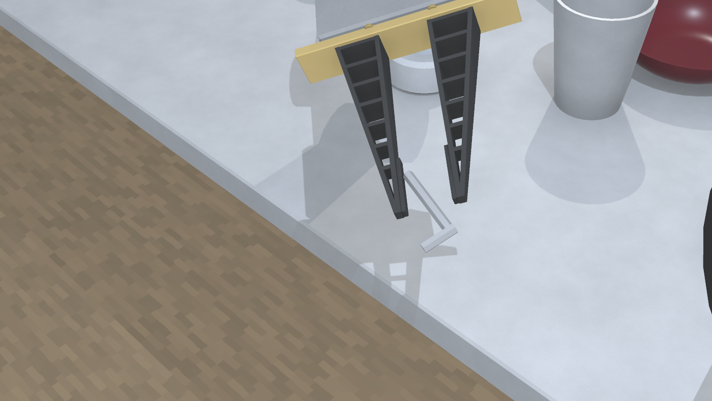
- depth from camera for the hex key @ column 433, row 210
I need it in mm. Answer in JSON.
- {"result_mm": 401}
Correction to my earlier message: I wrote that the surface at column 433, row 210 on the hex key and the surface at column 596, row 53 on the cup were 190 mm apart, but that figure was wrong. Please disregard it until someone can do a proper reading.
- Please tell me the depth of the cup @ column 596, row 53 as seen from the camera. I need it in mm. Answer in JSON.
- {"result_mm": 740}
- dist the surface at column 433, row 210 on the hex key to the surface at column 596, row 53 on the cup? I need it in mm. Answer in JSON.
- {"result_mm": 395}
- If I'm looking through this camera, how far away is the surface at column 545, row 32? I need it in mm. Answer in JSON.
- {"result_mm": 899}
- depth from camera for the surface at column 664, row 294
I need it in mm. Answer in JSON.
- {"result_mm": 648}
